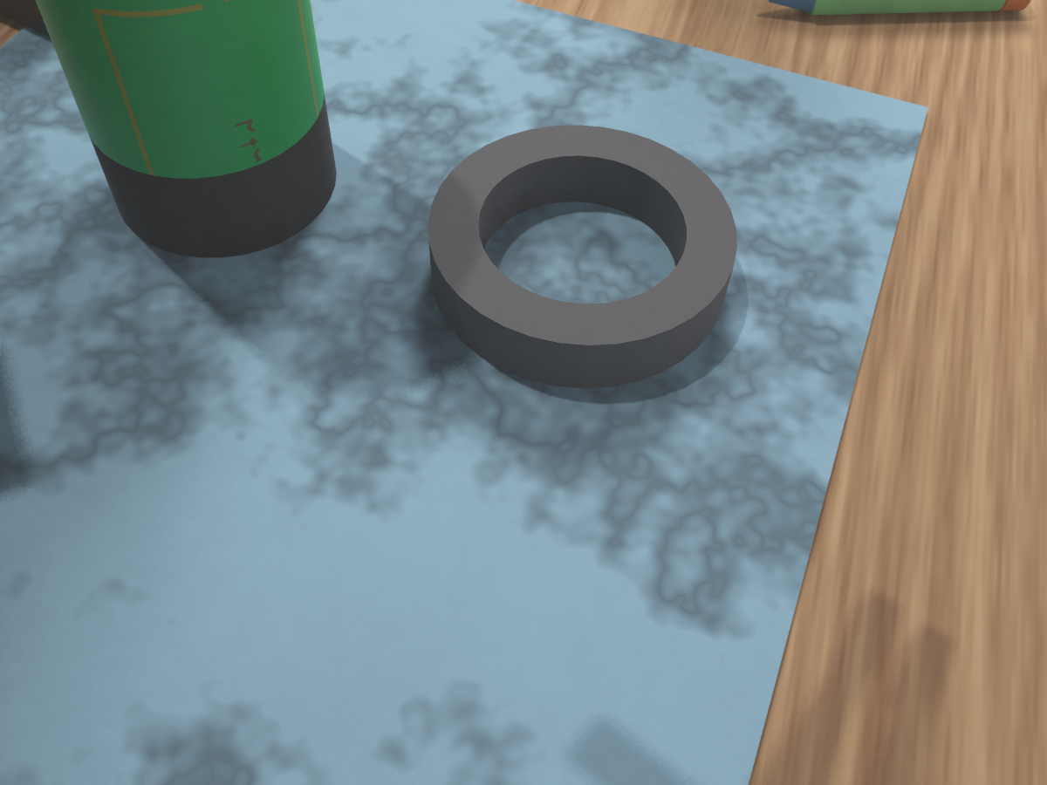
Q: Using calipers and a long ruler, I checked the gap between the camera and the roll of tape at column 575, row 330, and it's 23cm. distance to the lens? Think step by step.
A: Distance from the camera = 23.0 cm, as given
There's nothing to calculate: the depth is 23.0 cm.
